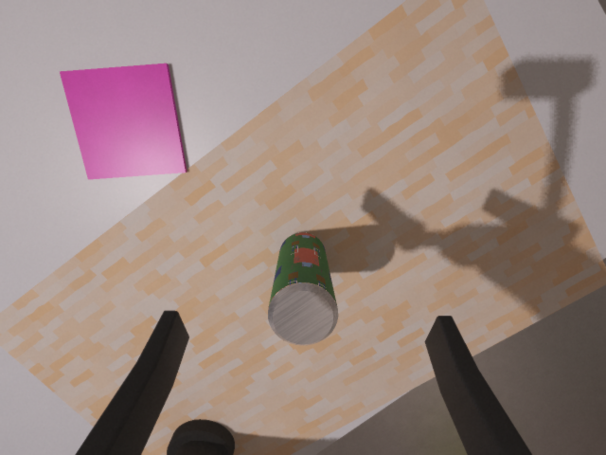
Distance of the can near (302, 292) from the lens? 22 cm, roughly.
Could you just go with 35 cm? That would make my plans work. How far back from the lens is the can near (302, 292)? Roughly 22 cm from the viewpoint.
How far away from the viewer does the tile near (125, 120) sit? Its depth is about 31 cm.
